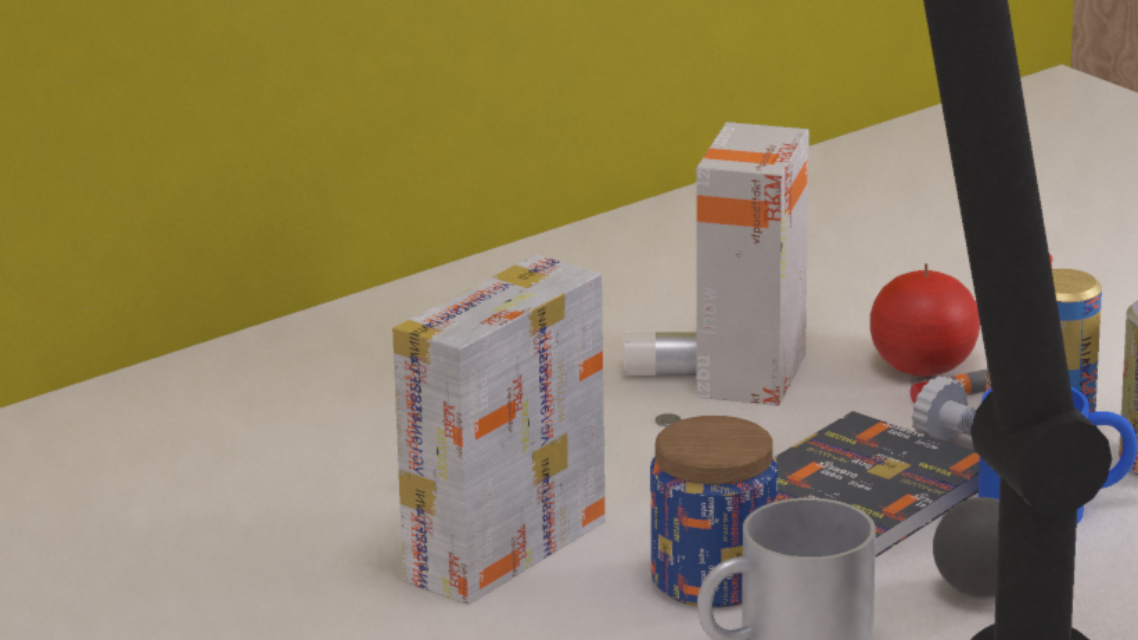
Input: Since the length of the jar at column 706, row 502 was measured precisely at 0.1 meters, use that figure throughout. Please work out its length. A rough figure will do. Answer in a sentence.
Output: Along its longest axis, the jar at column 706, row 502 measures 0.1 meters.
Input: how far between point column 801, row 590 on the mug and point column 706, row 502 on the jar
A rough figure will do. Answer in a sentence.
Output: The 3D distance between point column 801, row 590 on the mug and point column 706, row 502 on the jar comes to 0.1 meters.
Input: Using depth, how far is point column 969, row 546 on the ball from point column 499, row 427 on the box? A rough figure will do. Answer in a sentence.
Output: Measured point to point, point column 969, row 546 on the ball and point column 499, row 427 on the box are 0.3 meters apart.
